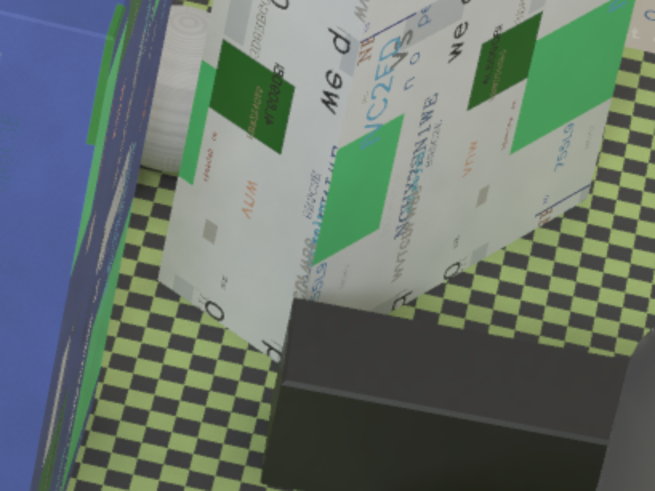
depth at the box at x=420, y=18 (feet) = 7.3
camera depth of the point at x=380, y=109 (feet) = 7.4
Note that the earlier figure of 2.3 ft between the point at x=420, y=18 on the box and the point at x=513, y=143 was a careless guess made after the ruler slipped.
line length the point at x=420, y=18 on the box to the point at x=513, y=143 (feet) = 0.4
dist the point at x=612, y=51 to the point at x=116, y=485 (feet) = 0.8
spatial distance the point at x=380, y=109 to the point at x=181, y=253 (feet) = 0.3
